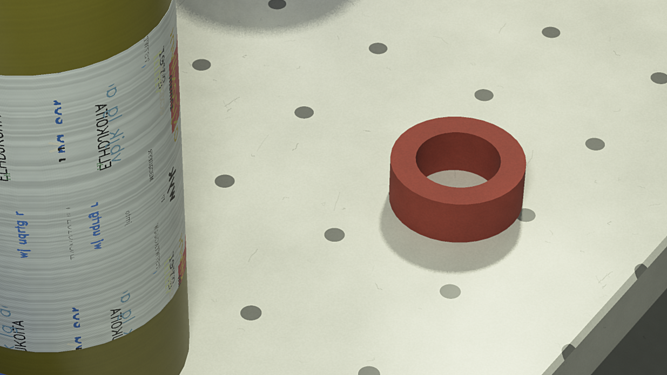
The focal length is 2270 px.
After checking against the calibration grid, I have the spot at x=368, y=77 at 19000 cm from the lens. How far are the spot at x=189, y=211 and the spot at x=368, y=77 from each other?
10.7 cm
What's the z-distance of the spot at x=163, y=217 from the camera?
73.3 cm
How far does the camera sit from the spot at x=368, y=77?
Roughly 91.6 cm. The 19000 cm figure must have the wrong number or unit.
